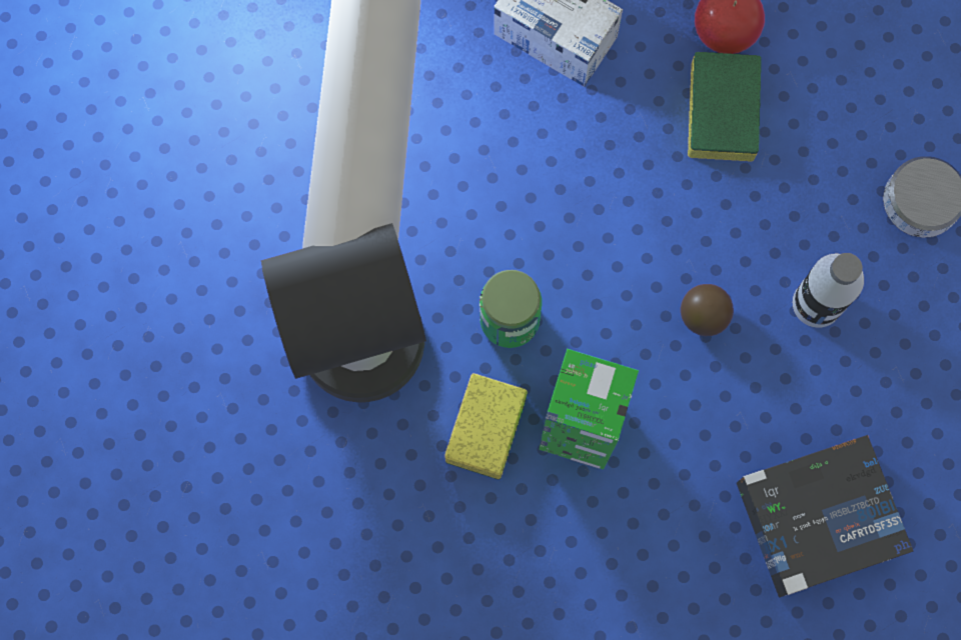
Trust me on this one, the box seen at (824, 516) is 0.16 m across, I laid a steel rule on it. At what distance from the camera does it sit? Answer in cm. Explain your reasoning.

Physical span: about 16.0 cm (your figure)
Opposite edges: (756, 539), (890, 492)
Span in the image = sqrt((890 - 756)^2 + (539 - 492)^2) = 142 px
Focal length: about 1630 px
Depth = focal length * physical span / span in the image = 1630 * 16.0 / 142 = 183.7 cm
